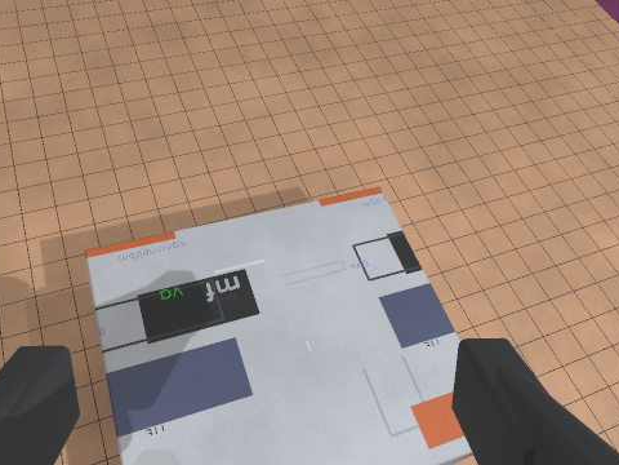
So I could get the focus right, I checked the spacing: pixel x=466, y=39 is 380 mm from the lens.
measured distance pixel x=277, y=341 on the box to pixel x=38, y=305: 120 mm
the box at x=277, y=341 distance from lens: 180 mm
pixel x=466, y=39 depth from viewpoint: 380 mm
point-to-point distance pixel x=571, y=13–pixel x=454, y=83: 141 mm
